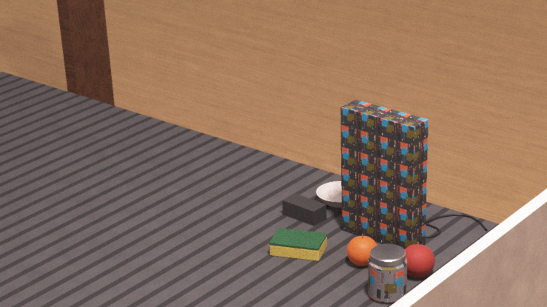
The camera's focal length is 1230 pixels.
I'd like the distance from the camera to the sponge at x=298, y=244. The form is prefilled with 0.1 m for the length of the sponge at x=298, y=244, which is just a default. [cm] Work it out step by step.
Physical size ≈ 11.8 cm
Endpoints: (270, 241), (325, 247)
Apparent size = sqrt((325 - 270)^2 + (247 - 241)^2) = 55 px
Distance from the camera = focal length * physical size / apparent size = 1230 * 11.8 / 55 = 263.9 cm
